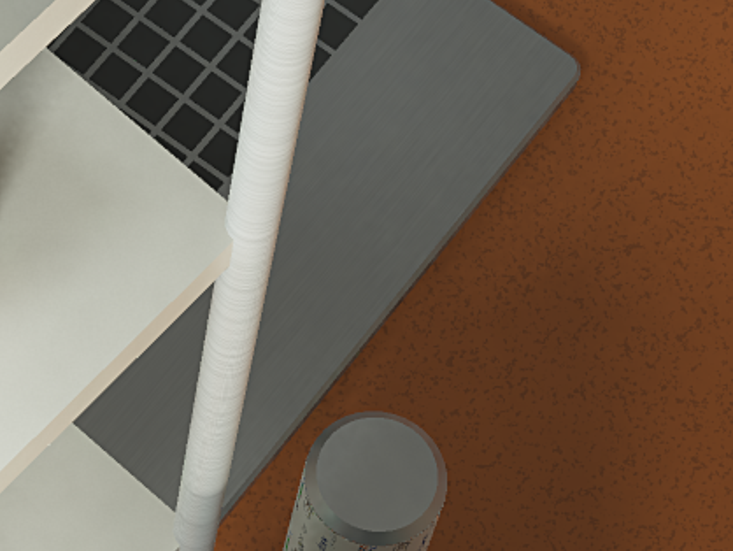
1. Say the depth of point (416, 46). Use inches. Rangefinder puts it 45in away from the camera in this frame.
45in.
